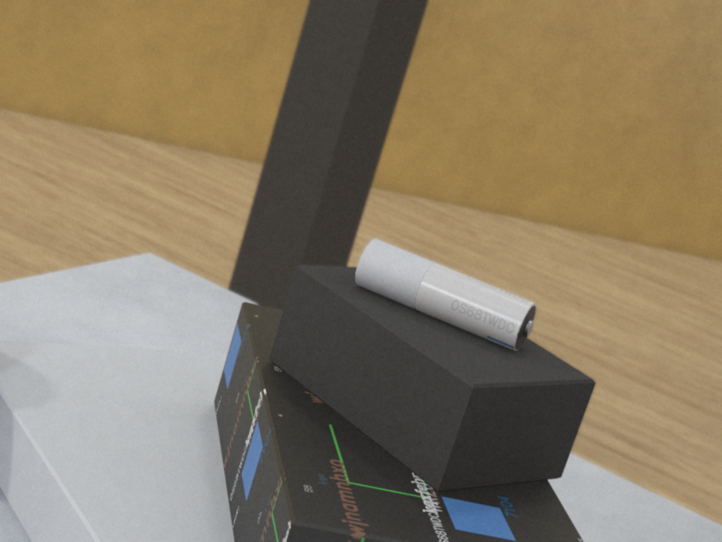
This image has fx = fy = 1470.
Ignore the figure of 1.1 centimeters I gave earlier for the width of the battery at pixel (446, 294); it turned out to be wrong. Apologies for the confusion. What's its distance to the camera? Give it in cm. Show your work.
True span ≈ 1.4 cm
Opposite edges: (436, 317), (455, 271)
Span in pixels = √((455 − 436)² + (317 − 271)²) = 50 px
Depth = focal length × true span / span in pixels = 1470 × 1.4 / 50 = 41.2 cm
